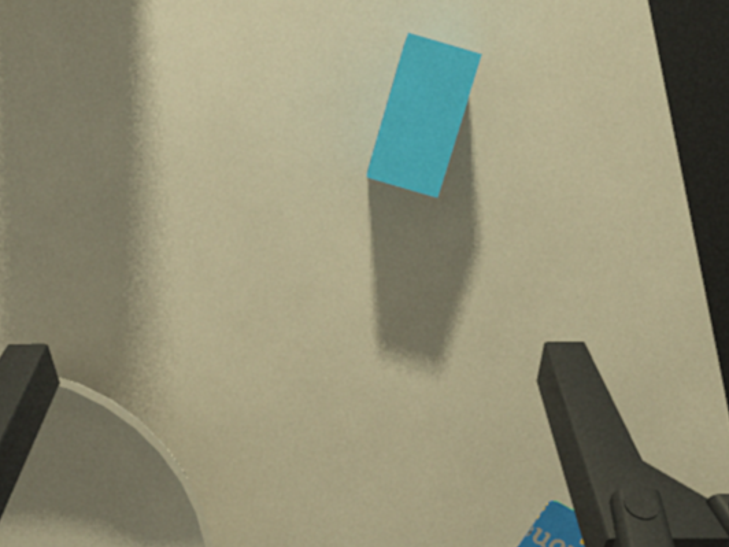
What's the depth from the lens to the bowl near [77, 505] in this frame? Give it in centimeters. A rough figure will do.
approximately 31 cm
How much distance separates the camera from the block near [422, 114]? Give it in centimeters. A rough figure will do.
approximately 25 cm
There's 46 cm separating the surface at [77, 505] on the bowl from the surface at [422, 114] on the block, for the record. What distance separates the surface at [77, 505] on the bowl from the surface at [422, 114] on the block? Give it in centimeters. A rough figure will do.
46 cm
